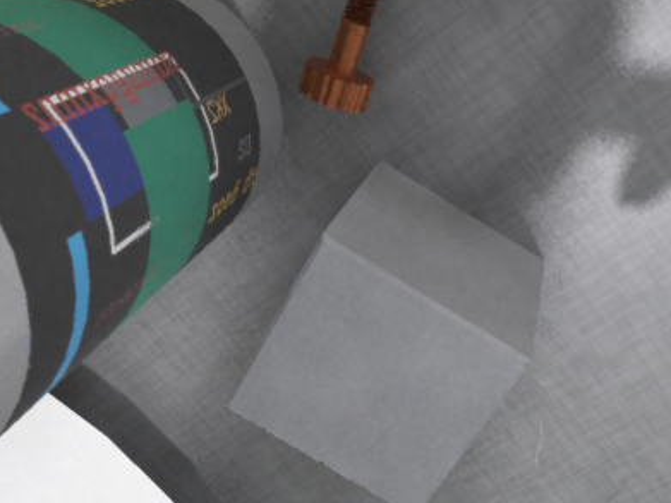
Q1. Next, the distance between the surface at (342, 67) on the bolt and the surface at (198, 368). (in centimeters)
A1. About 8.6 centimetres

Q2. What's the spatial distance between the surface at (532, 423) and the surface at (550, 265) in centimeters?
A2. About 4 centimetres

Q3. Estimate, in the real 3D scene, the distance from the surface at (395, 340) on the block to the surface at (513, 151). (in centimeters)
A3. About 5.6 centimetres

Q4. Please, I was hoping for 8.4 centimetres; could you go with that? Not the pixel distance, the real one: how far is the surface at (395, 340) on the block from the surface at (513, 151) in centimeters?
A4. About 5.6 centimetres

